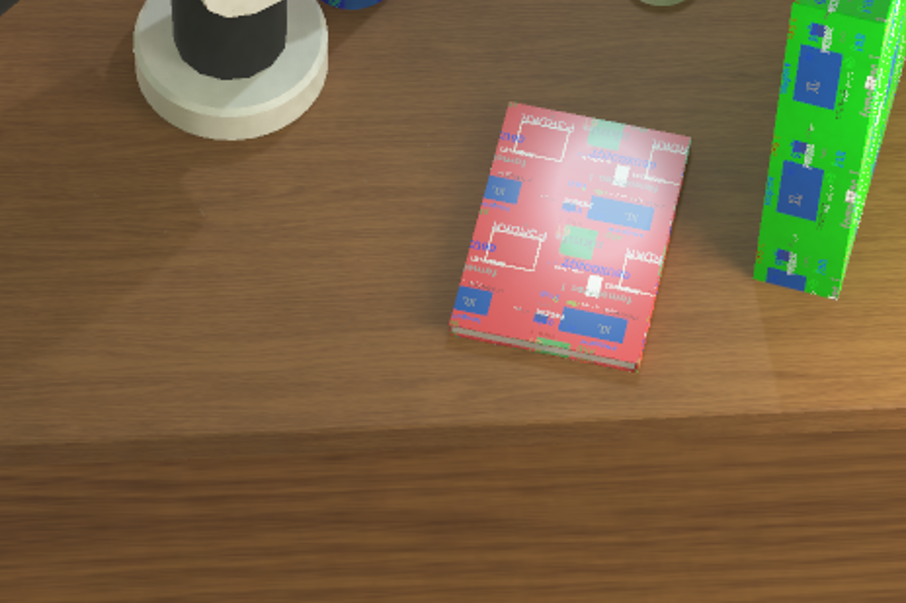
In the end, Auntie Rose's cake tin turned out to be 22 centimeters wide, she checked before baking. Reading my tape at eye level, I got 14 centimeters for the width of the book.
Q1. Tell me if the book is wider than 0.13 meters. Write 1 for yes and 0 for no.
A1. 1

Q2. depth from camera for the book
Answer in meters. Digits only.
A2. 2.96

